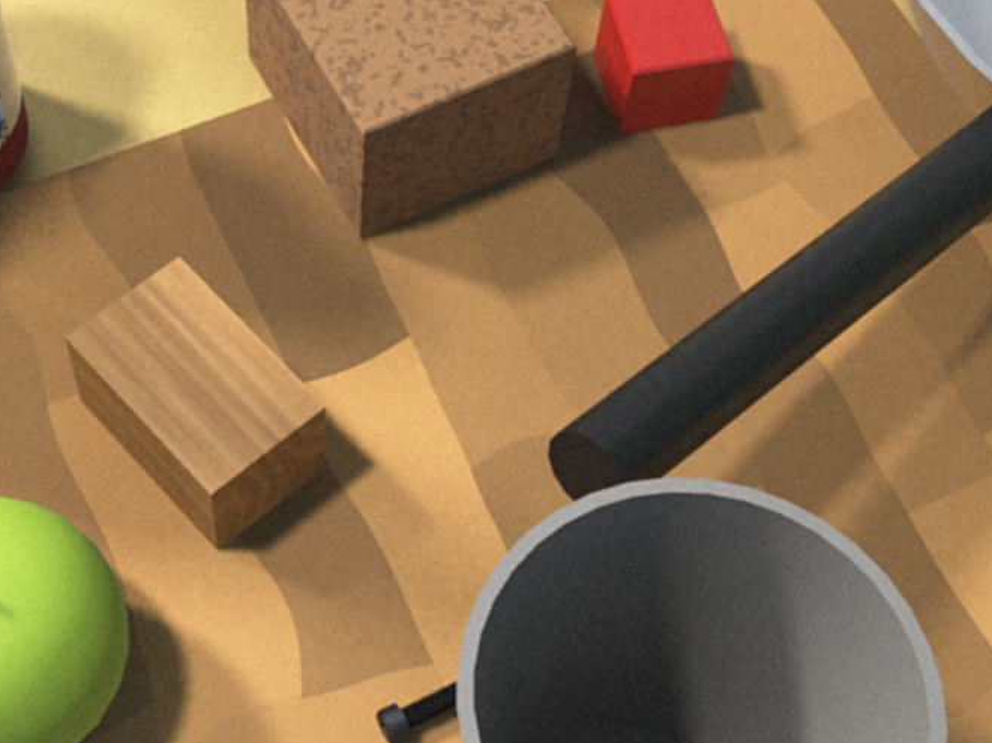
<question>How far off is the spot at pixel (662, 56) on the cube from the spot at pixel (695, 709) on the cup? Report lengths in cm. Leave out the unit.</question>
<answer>18.1</answer>
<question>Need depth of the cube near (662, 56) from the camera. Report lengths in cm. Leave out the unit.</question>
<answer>49.2</answer>
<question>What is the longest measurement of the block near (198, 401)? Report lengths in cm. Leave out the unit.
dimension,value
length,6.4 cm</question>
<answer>6.4</answer>
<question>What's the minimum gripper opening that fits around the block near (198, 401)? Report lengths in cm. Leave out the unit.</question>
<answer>4.4</answer>
